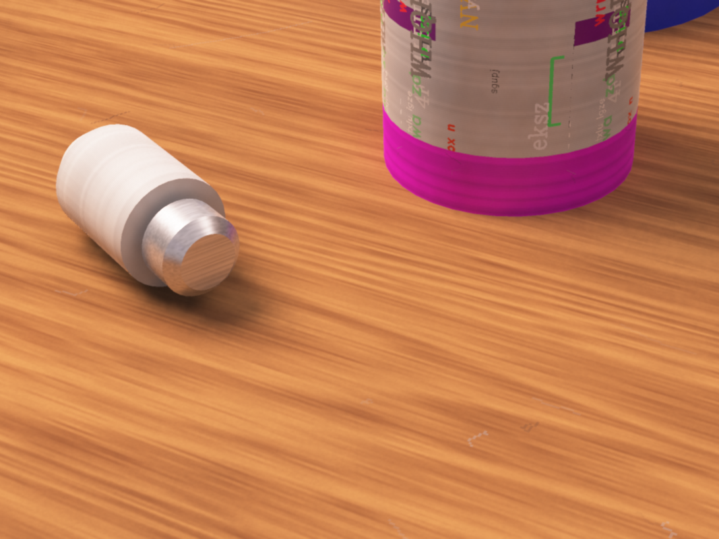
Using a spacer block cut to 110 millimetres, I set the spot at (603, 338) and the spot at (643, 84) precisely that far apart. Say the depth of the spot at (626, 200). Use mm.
328 millimetres.

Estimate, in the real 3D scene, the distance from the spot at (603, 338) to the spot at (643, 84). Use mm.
110 millimetres.

